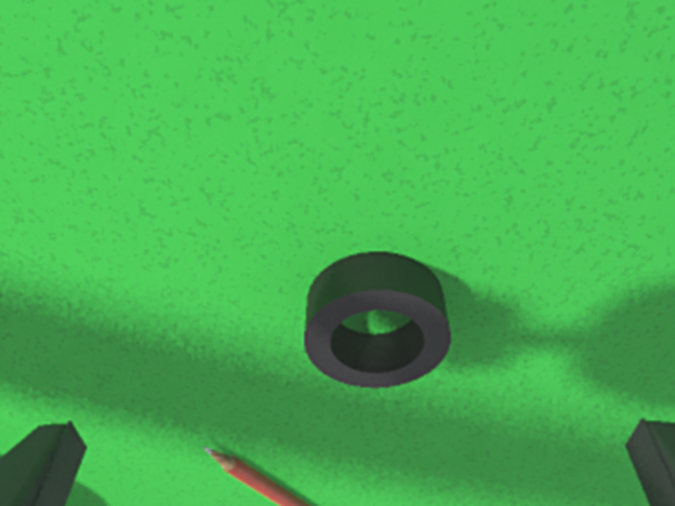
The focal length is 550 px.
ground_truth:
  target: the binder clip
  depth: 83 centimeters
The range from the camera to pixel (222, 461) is 26 centimeters.
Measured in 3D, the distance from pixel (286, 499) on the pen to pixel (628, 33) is 25 centimeters.
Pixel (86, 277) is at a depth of 19 centimeters.
